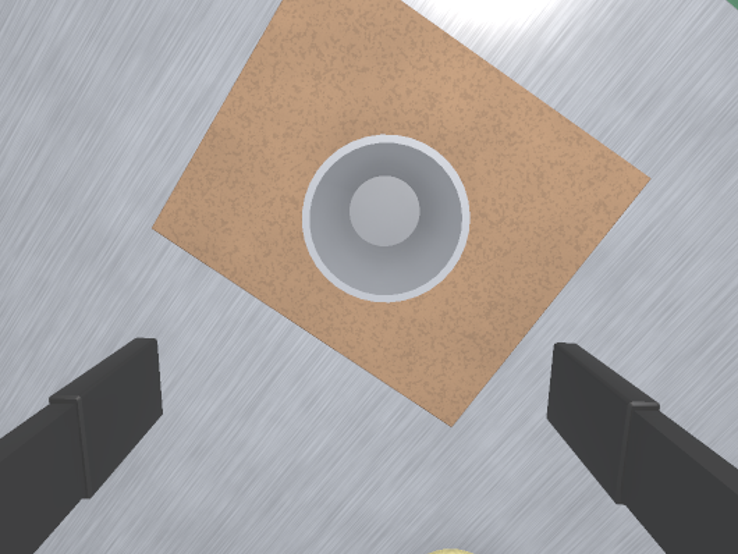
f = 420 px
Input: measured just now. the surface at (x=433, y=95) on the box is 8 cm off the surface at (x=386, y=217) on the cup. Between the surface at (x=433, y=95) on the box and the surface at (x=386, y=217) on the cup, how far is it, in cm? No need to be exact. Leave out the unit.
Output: 8
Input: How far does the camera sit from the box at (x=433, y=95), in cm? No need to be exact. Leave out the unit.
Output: 25
